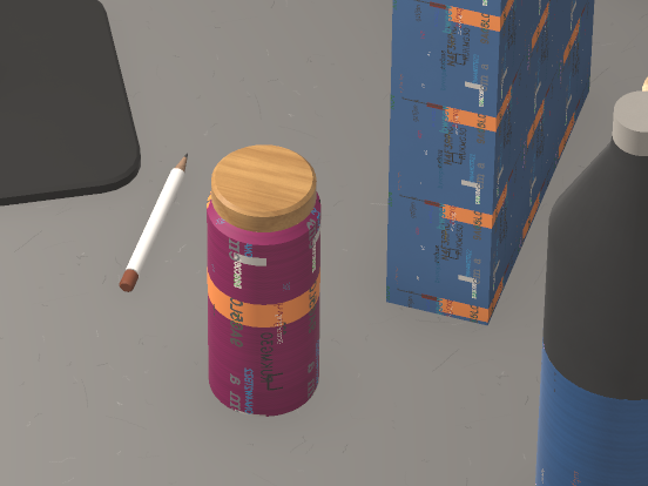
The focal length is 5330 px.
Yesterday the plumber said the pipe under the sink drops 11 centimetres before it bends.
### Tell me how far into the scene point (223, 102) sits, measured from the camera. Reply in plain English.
Somewhere near 306 centimetres.

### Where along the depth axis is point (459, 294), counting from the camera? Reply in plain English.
Maybe 292 centimetres.

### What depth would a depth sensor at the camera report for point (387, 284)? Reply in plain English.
Around 293 centimetres.

